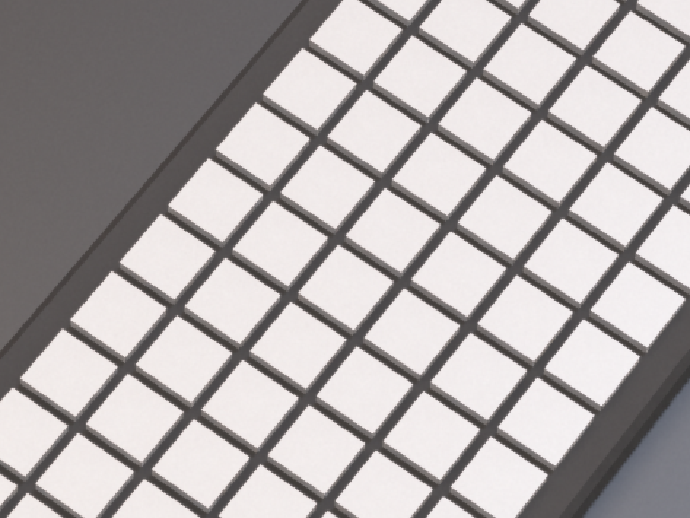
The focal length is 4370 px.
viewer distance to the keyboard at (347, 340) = 102 cm
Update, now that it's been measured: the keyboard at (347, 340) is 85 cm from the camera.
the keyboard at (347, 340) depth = 85 cm
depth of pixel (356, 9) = 88 cm
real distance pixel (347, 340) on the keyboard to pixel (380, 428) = 2 cm
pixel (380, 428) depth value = 84 cm
